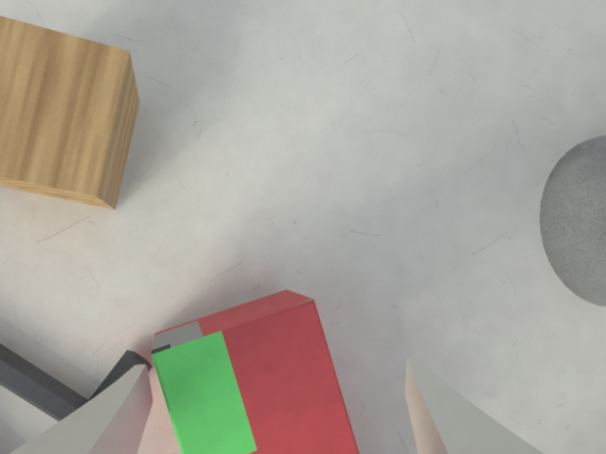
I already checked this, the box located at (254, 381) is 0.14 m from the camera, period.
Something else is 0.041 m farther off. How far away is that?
0.181 m
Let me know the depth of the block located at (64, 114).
roughly 0.124 m
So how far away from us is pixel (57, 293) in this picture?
roughly 0.163 m
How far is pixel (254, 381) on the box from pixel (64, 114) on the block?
roughly 0.083 m
